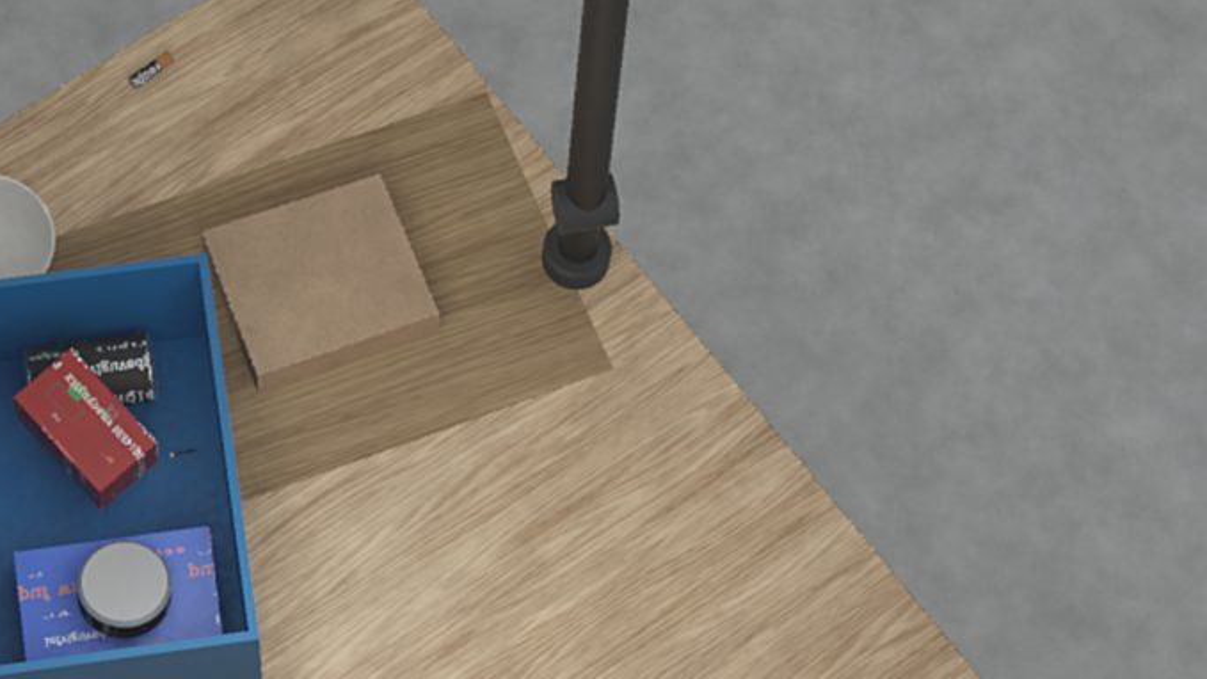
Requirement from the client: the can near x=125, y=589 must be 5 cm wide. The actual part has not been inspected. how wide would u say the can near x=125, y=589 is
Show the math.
Distance ≈ 279.0 cm
Edges: (77, 589), (171, 589)
Apparent size = 171 - 77 = 94 px
Focal length ≈ 3100 px
Physical size = distance * apparent size / focal length = 279.0 * 94 / 3100 = 8.5 cm
